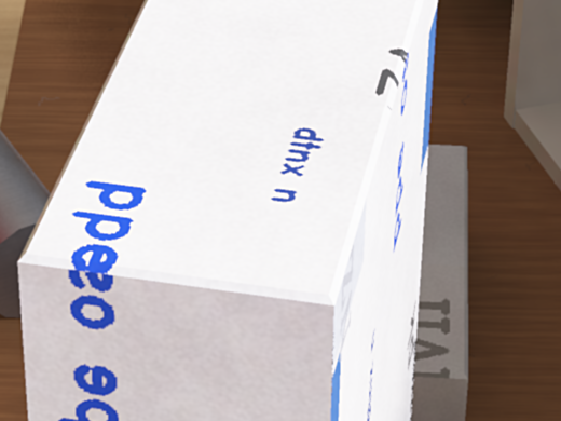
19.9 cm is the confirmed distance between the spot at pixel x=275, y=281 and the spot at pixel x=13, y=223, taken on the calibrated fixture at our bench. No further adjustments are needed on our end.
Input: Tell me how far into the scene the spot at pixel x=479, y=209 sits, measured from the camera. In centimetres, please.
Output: 43.4 cm
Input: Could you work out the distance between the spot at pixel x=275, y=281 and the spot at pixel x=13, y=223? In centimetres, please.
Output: 19.9 cm
